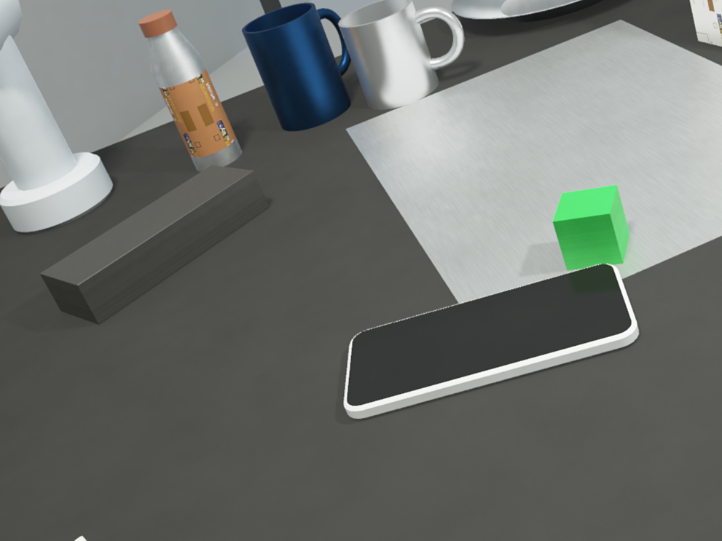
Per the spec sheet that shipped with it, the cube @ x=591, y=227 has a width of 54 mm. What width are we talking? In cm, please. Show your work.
True size = 5.4 cm, as given
Answer: 5.4 cm
